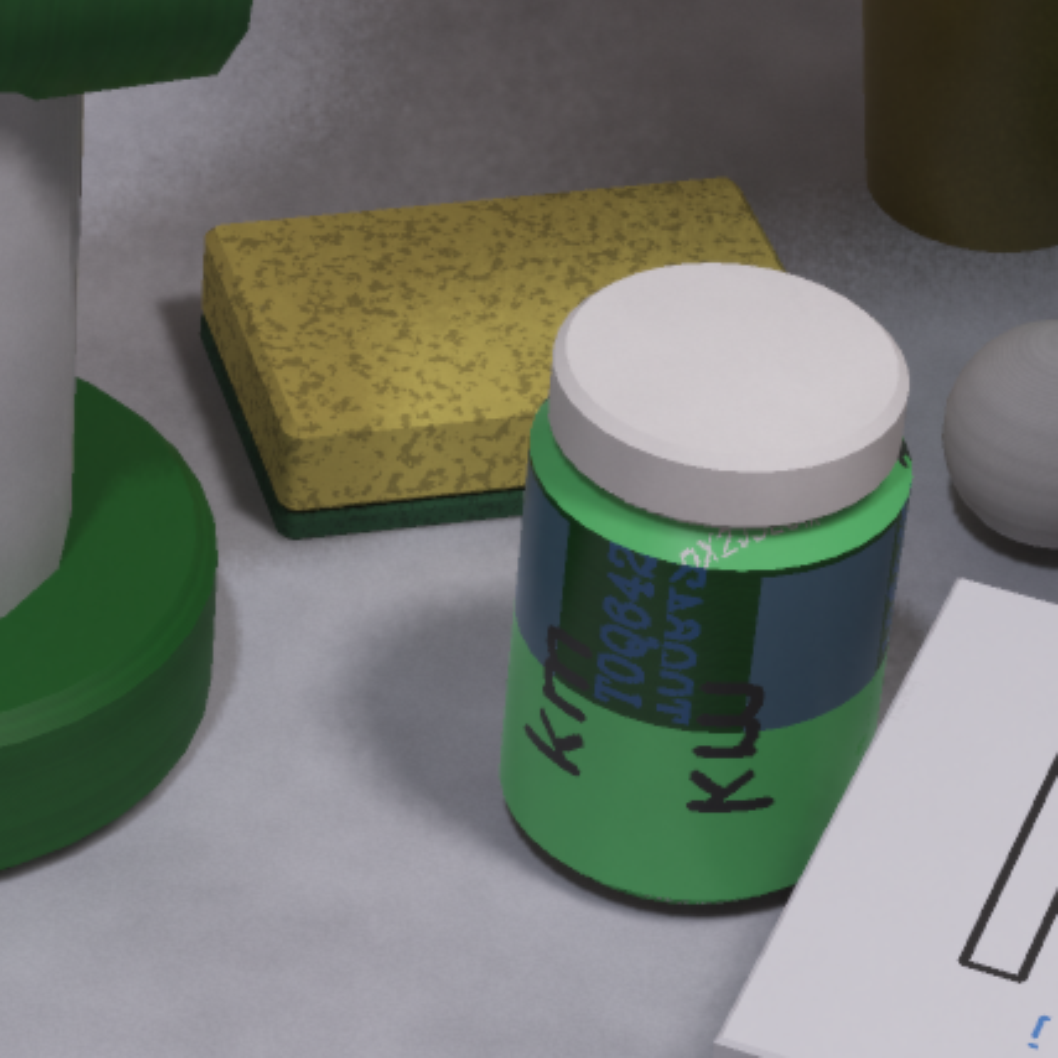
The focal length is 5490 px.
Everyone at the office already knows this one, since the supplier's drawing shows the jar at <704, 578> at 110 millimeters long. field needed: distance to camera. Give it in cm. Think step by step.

Actual span ≈ 11.0 cm (given)
Edge pixels: (657, 900), (748, 265)
Span in the image = sqrt((748 - 657)^2 + (900 - 265)^2) = 641 px
Distance = focal length * actual span / span in the image = 5490 * 11.0 / 641 = 94.2 cm
